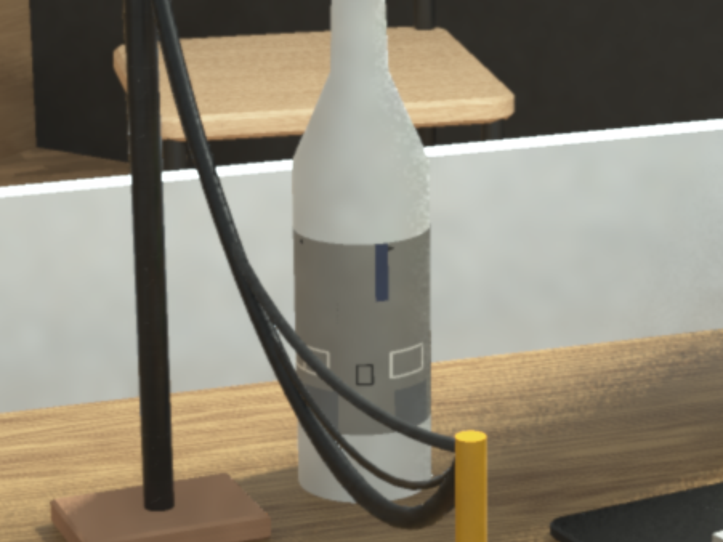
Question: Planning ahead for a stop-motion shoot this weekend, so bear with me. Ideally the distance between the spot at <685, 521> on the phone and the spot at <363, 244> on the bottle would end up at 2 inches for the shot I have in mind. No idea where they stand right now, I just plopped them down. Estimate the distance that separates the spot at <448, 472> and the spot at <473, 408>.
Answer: 23 inches

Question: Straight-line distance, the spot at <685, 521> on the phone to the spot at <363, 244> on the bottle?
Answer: 9 inches

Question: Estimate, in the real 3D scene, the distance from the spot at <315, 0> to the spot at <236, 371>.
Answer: 107 inches

